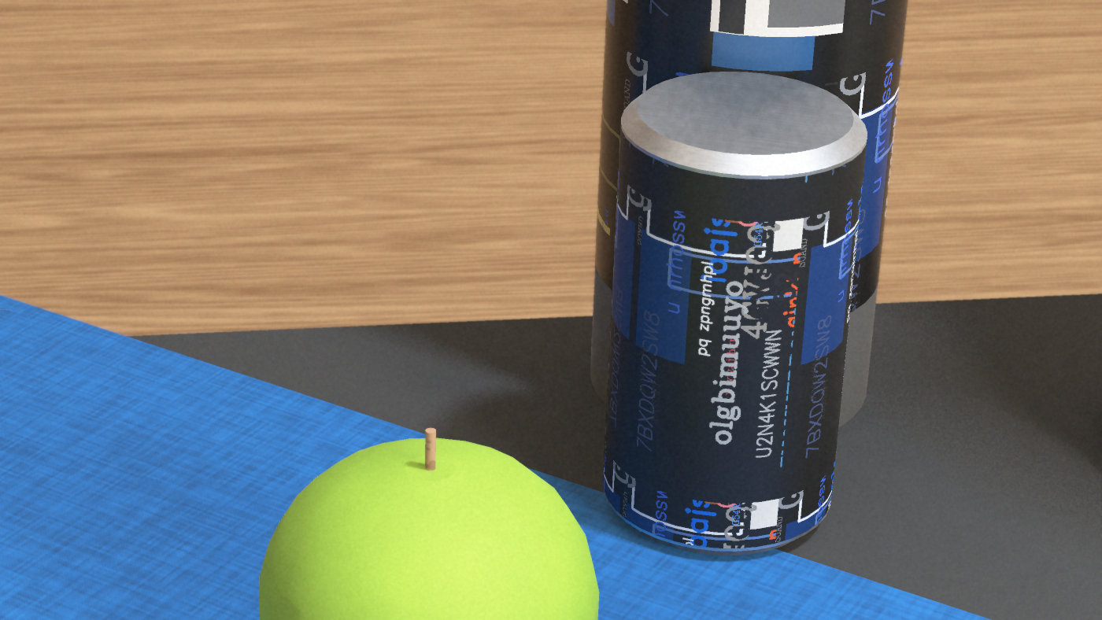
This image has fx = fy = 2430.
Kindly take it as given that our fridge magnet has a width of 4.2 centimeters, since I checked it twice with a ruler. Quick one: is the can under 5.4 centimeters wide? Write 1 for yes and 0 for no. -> 0
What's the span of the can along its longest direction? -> 13.4 centimeters.
